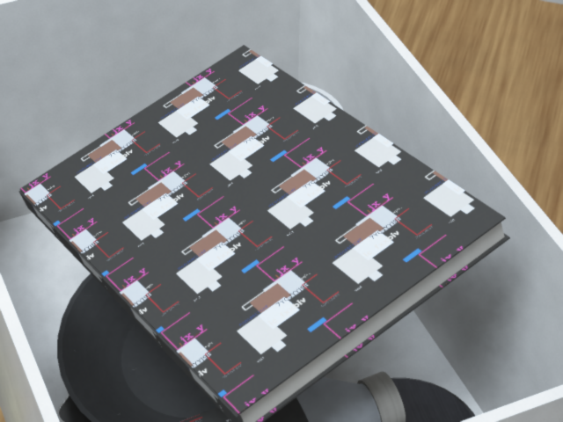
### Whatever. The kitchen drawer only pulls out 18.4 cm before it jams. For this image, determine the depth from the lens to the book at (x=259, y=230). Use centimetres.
It's 65.7 centimeters away.

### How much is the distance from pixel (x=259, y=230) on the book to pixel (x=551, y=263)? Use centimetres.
Somewhere around 14.2 centimeters.

